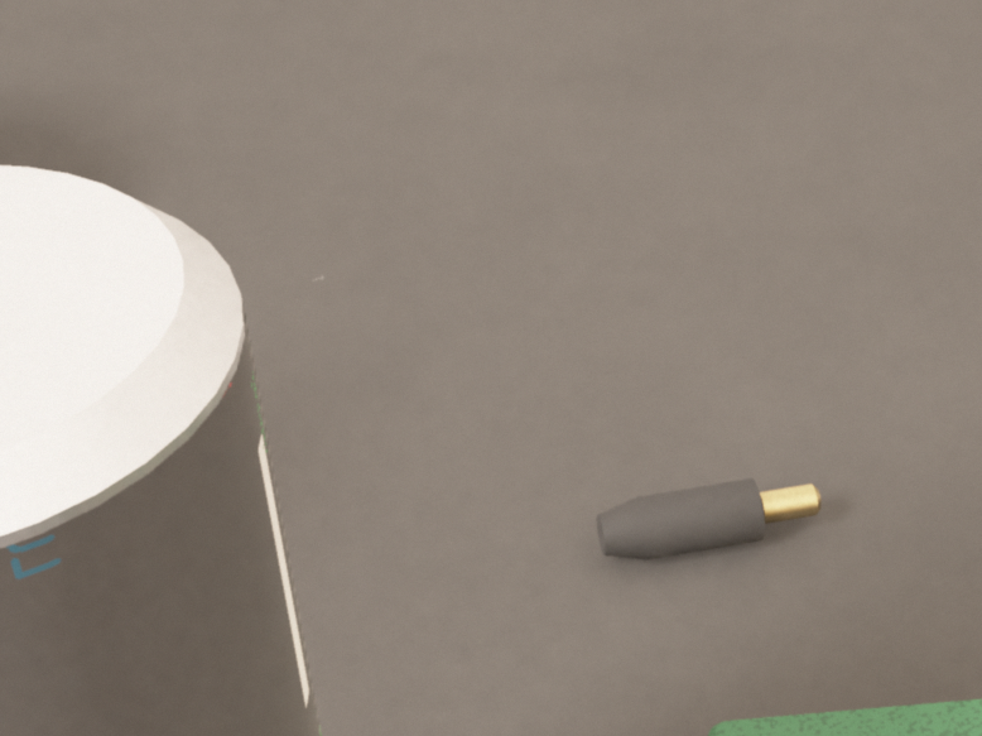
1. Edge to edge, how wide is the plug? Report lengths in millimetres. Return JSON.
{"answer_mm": 11}
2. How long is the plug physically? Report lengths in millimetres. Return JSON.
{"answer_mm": 39}
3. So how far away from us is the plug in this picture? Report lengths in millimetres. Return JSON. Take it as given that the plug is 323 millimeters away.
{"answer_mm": 323}
